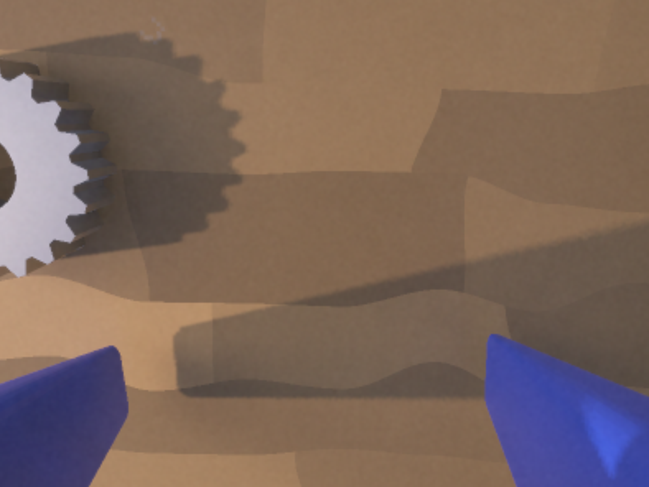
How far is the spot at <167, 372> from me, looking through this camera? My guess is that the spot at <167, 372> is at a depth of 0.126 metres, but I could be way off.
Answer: 0.113 metres
